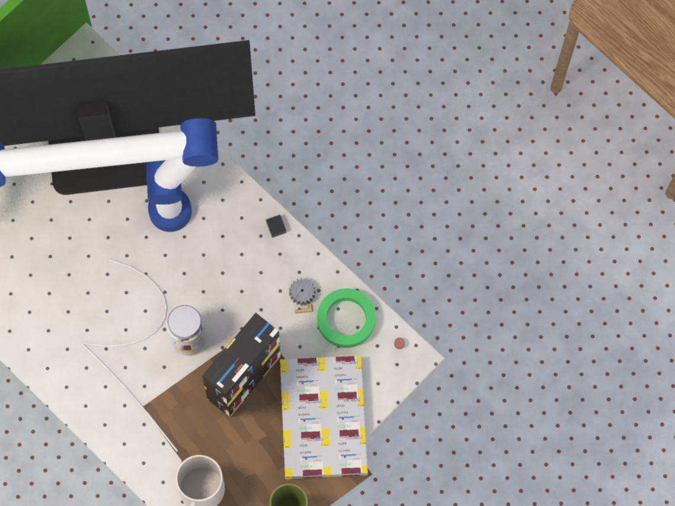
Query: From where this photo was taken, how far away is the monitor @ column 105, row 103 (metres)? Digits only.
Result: 4.02
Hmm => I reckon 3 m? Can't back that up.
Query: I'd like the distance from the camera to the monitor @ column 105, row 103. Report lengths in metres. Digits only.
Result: 4.02
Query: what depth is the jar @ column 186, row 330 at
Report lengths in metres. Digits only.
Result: 4.05
